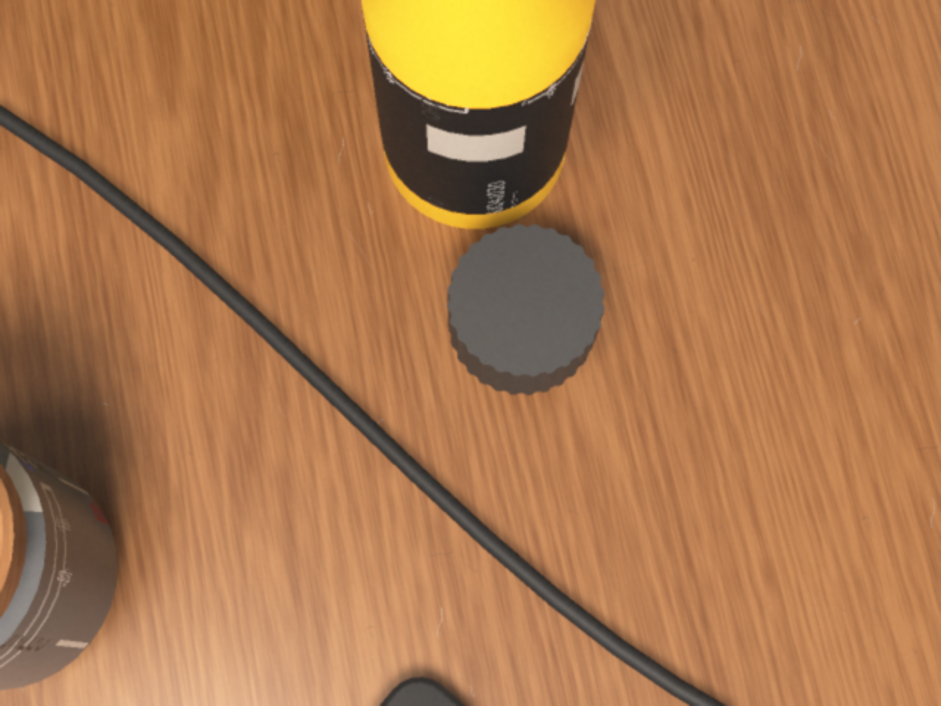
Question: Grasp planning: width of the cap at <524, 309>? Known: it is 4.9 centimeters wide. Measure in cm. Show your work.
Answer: Real size = 4.9 cm (as stated)
No estimate is needed, so the answer is 4.9 cm.
